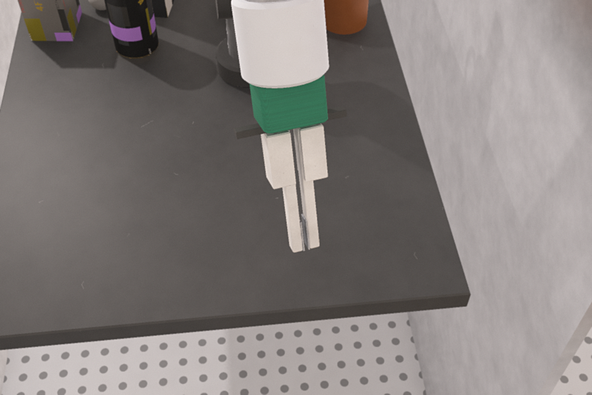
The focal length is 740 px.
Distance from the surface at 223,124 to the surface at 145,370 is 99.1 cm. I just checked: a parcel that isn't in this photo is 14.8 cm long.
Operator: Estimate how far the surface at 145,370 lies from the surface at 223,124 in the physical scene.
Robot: It's 99.1 cm, as stated.
